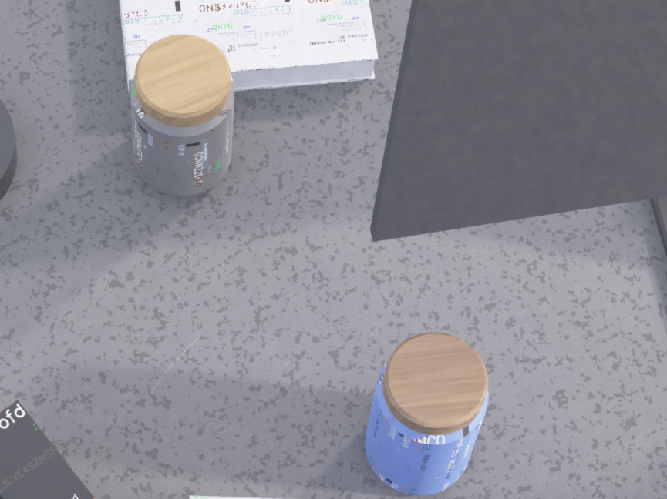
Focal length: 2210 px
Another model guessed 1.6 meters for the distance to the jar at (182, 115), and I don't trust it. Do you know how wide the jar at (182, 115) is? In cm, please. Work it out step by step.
Depth: about 129.7 cm
Edge pixels: (132, 115), (233, 115)
Size in the image = 233 - 132 = 101 px
True size = depth * size in the image / focal length = 129.7 * 101 / 2210 = 5.9 cm
